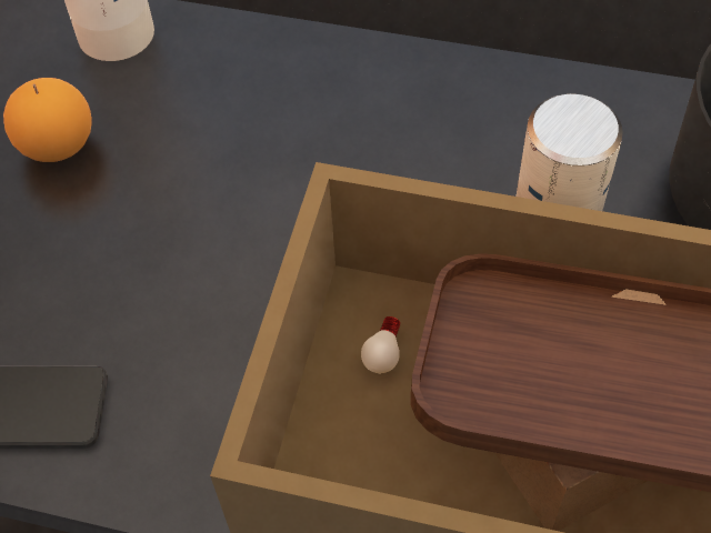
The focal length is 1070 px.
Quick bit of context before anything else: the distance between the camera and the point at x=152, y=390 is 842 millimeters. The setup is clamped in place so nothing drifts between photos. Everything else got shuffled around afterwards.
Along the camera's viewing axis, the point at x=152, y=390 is 842 millimeters out.
